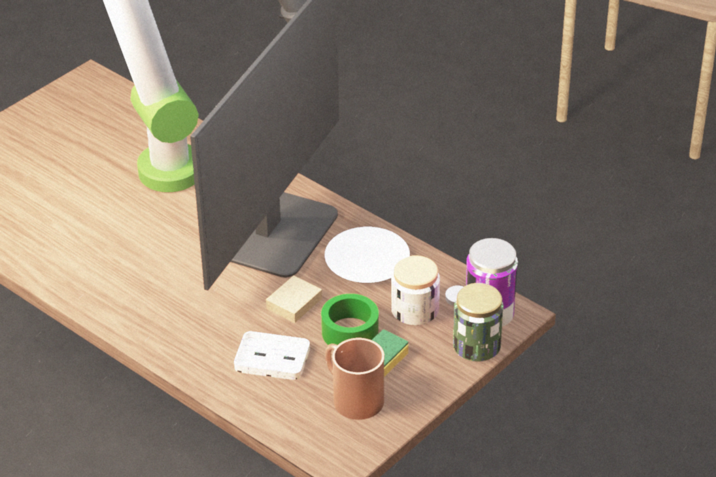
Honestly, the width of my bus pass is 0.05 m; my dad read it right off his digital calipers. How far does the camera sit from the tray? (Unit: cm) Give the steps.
Real span: about 12.2 cm
Opposite edges: (238, 350), (306, 360)
Span in the image = sqrt((306 - 238)^2 + (360 - 350)^2) = 69 px
Focal length: about 1810 px
Depth = focal length * real span / span in the image = 1810 * 12.2 / 69 = 320.0 cm
